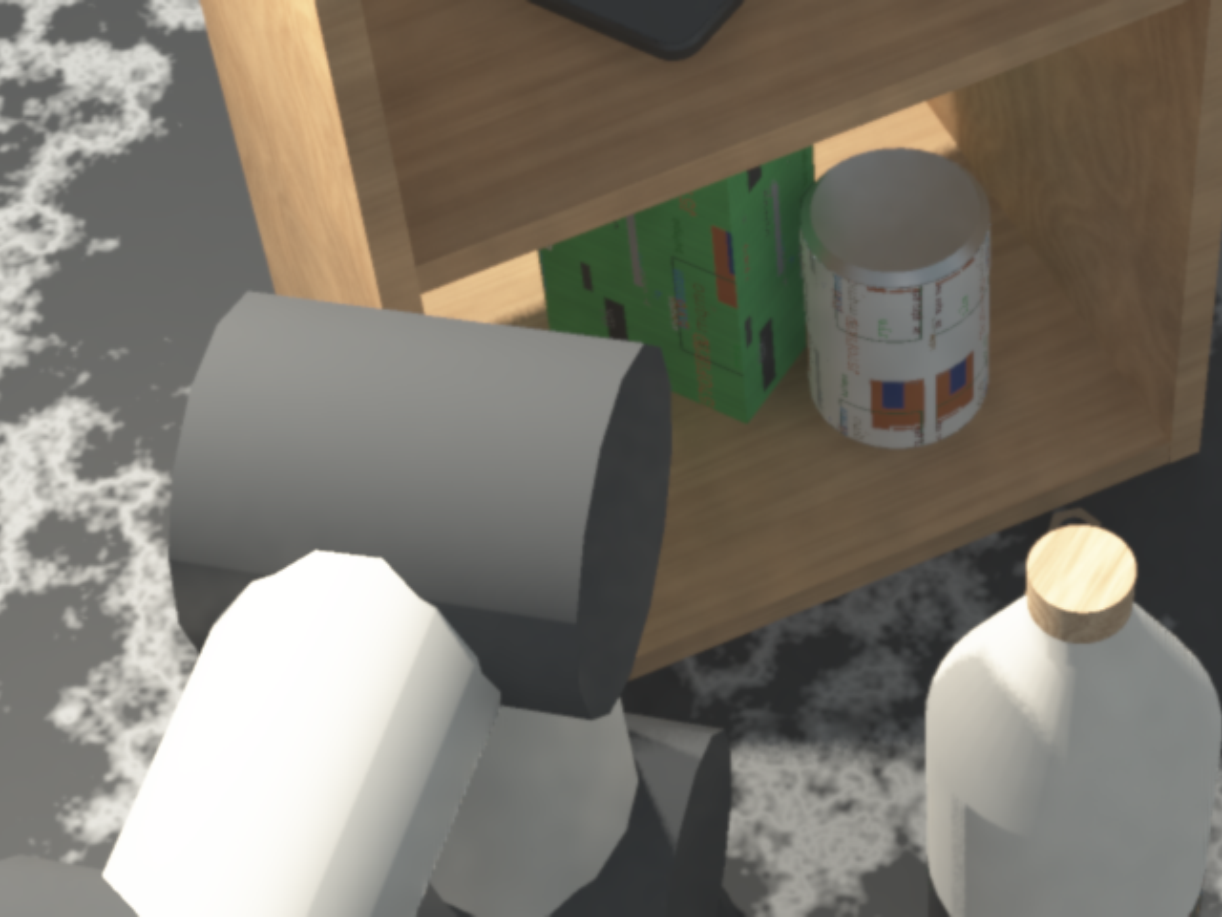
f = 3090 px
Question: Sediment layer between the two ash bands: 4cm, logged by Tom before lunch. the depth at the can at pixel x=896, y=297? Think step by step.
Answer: Physical size: about 12.5 cm
Edges: (895, 148), (895, 447)
Size in pixels = 447 - 148 = 299 px
Distance from the camera = focal length * physical size / size in pixels = 3090 * 12.5 / 299 = 129.2 cm
